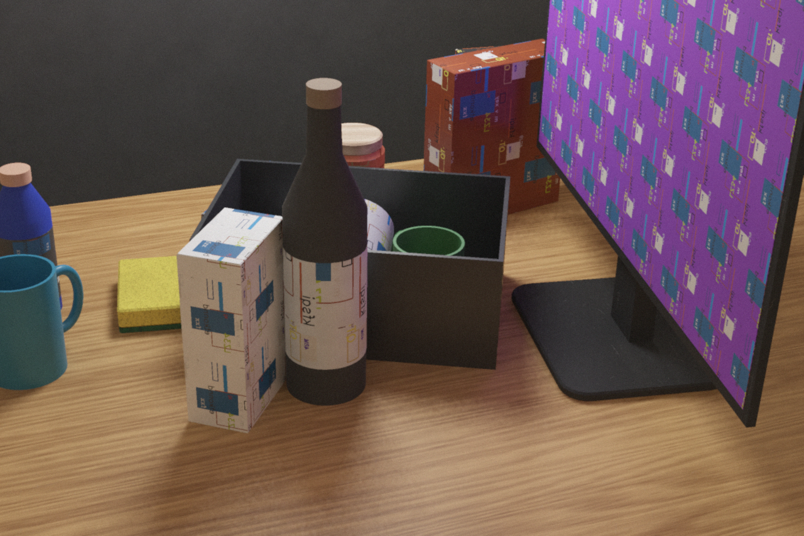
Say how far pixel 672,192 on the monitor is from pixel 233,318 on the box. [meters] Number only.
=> 0.397
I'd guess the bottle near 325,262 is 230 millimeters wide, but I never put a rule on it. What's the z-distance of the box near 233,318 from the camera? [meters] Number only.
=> 1.044
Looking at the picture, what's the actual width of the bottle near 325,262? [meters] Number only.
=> 0.074
